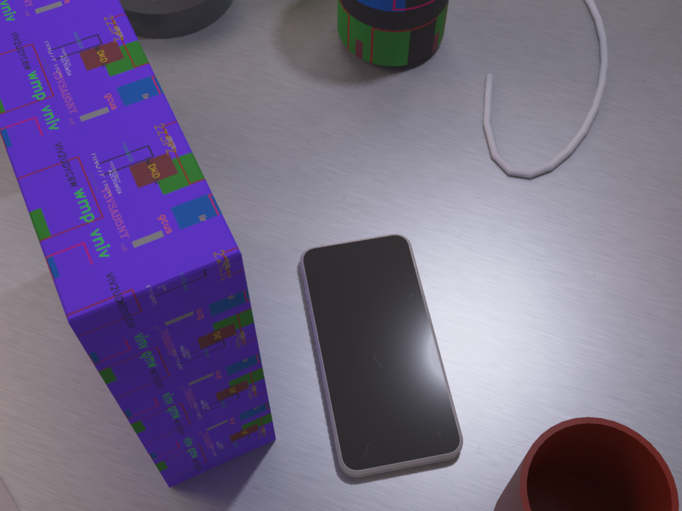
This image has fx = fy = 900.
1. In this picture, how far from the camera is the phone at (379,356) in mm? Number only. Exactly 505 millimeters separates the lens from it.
505
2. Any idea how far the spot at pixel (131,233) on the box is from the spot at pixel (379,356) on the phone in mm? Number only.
224
